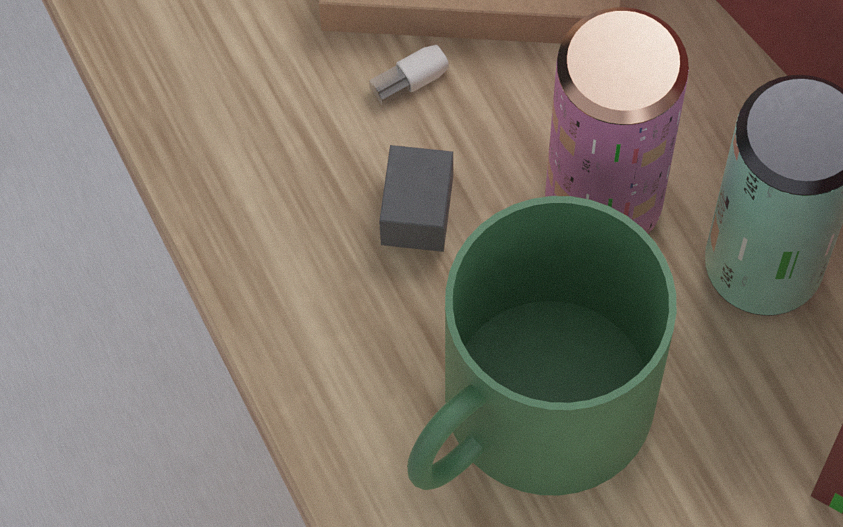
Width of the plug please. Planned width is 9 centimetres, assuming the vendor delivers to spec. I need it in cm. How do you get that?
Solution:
Distance: about 110.6 cm
Endpoints: (401, 60), (417, 89)
Size in pixels = sqrt((417 - 401)^2 + (89 - 60)^2) = 33 px
Focal length: about 2420 px
True size = distance * size in pixels / focal length = 110.6 * 33 / 2420 = 1.5 cm
